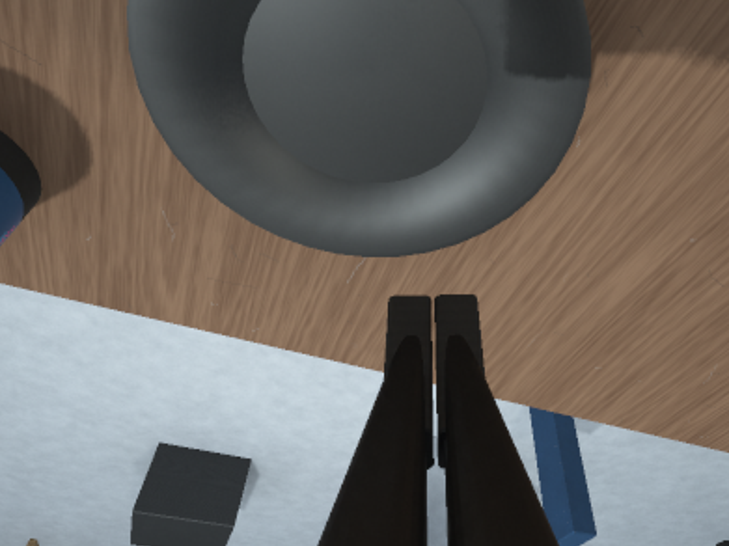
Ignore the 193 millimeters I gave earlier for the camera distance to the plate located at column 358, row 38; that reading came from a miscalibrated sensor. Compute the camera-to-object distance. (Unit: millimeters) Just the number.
191

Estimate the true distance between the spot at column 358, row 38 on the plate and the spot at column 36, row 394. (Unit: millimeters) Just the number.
2046

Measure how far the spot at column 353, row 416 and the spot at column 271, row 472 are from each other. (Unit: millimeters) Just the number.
565

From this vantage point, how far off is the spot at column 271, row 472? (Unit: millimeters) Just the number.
2209

